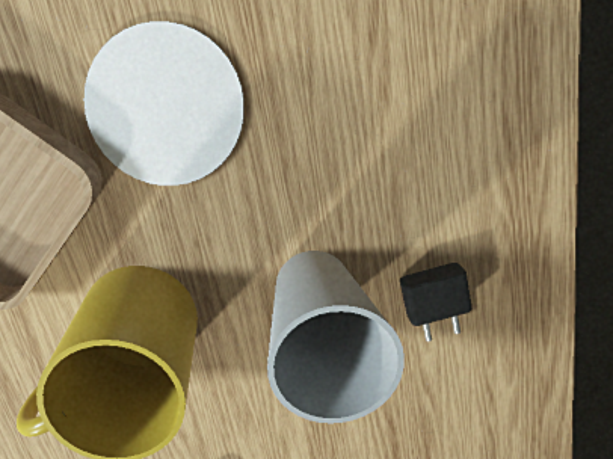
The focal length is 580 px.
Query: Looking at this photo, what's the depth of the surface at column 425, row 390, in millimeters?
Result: 413 millimeters
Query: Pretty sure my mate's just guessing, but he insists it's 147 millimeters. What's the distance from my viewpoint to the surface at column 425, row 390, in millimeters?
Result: 413 millimeters
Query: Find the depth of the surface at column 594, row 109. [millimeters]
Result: 859 millimeters
